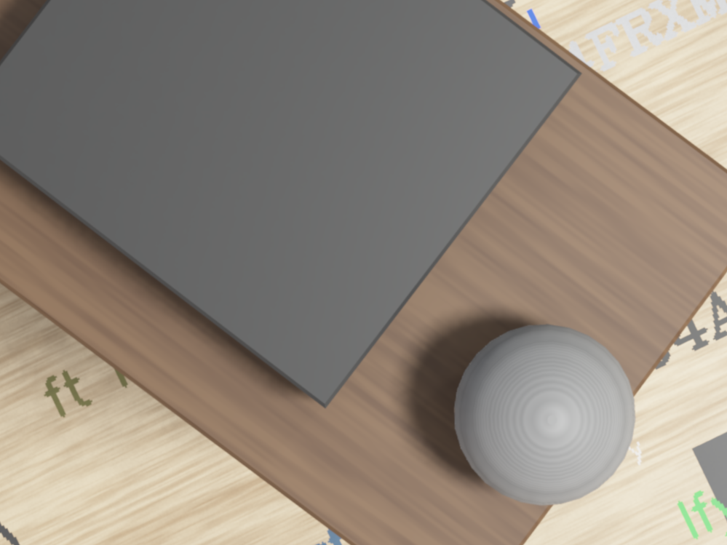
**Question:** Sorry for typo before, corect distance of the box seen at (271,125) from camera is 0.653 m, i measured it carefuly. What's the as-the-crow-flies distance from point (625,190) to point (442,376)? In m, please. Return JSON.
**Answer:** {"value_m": 0.083}

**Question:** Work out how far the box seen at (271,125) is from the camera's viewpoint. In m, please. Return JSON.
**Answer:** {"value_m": 0.653}

